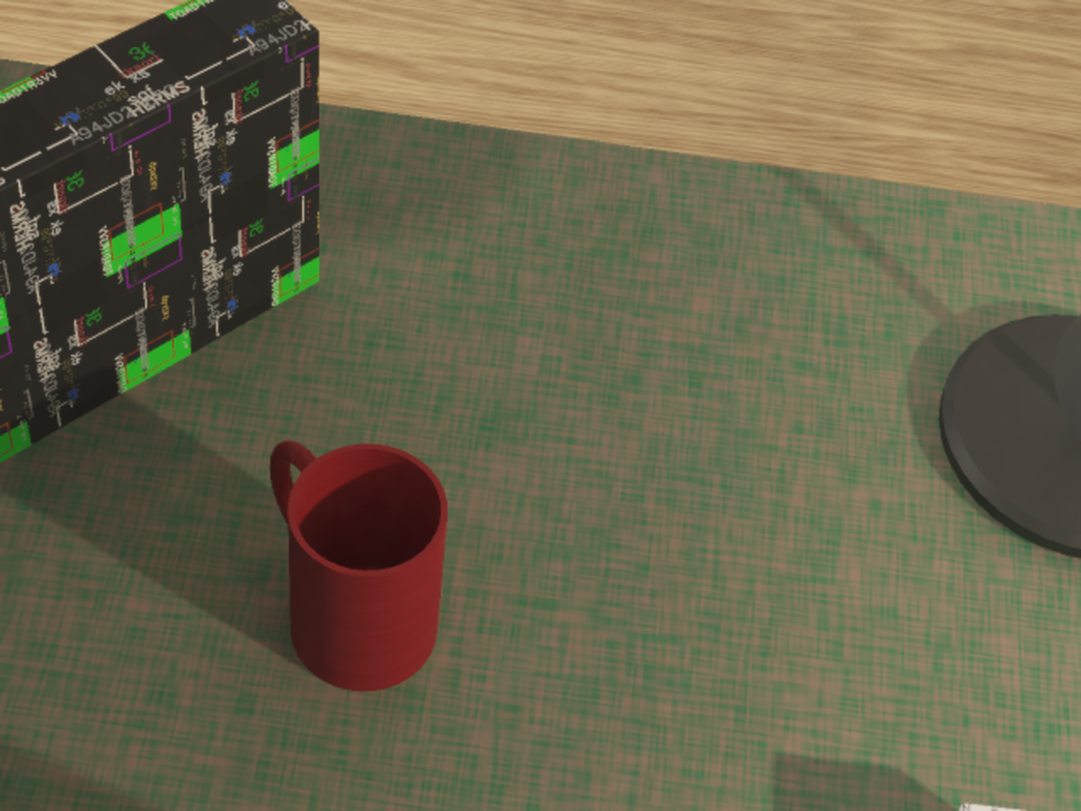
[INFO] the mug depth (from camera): 99 cm
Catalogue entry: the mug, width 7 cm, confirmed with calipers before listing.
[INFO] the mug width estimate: 7 cm
